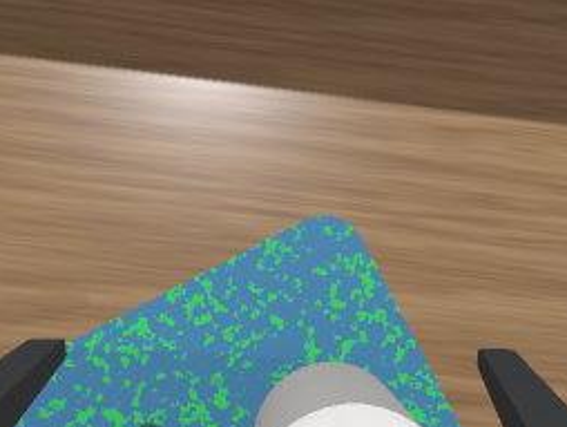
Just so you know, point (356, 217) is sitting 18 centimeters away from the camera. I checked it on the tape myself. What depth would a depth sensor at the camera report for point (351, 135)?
It's 18.2 centimeters away.

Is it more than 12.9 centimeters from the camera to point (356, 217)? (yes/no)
Yes.

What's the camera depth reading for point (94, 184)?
The camera is 18 centimeters from point (94, 184).

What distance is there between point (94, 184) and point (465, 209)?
I get 11.4 centimeters.

